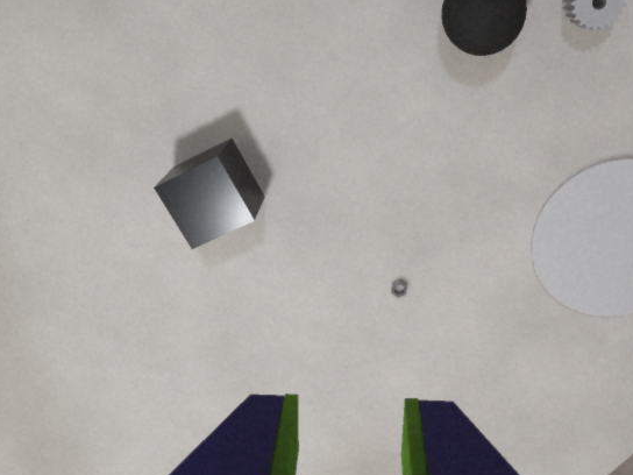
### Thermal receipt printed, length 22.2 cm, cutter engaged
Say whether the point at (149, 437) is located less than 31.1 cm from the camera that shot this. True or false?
false

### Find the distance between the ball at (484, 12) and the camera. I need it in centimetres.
approx. 32.5 cm

